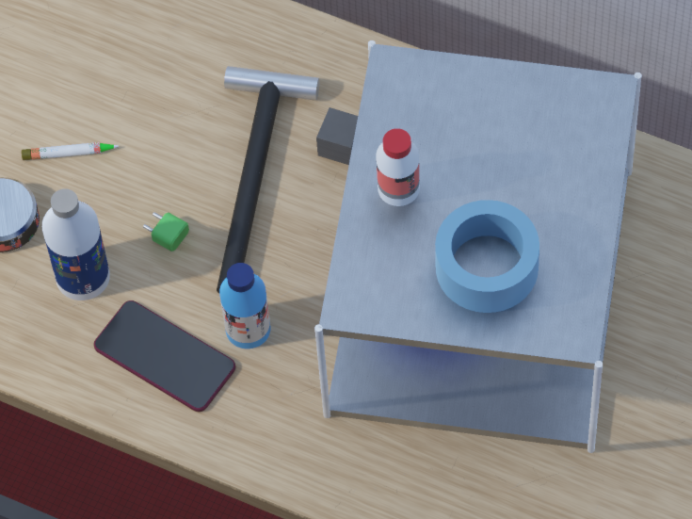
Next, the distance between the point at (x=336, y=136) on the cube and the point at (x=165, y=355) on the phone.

0.33m

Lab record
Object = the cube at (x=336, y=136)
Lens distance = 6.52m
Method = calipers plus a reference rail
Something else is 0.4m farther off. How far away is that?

6.92m

